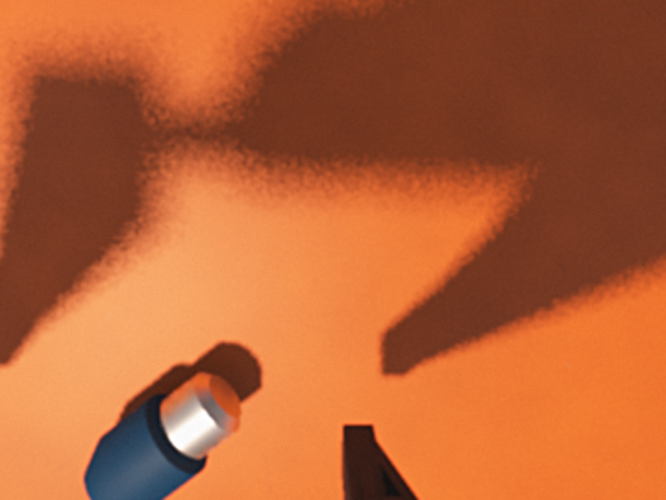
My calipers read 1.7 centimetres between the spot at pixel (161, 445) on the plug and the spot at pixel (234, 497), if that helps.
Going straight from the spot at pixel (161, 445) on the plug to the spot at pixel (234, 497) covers 1.7 centimetres.
